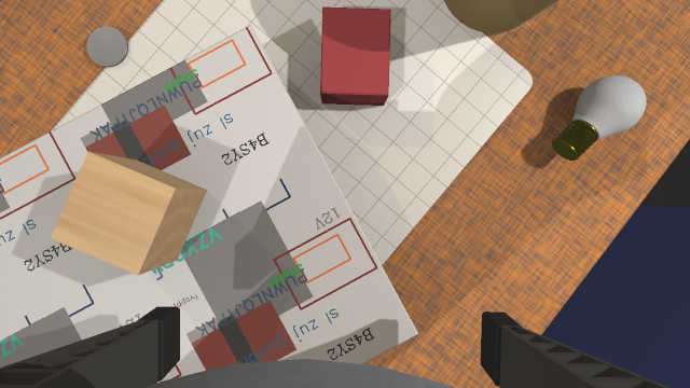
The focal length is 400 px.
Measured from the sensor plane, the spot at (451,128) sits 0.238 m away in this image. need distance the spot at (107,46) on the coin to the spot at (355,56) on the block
0.148 m
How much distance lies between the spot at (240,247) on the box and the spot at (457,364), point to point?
0.151 m
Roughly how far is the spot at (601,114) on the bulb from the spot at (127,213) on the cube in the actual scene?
0.235 m
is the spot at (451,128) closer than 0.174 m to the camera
no
